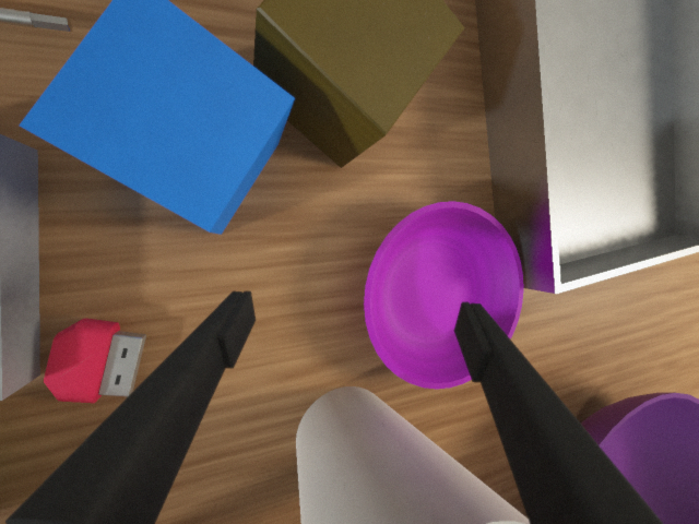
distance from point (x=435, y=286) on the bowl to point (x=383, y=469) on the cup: 9.7 cm
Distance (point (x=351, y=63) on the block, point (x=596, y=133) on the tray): 19.5 cm
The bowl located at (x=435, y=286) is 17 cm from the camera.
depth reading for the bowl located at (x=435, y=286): 17 cm
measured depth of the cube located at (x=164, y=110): 8.4 cm
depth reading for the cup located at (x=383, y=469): 9.4 cm
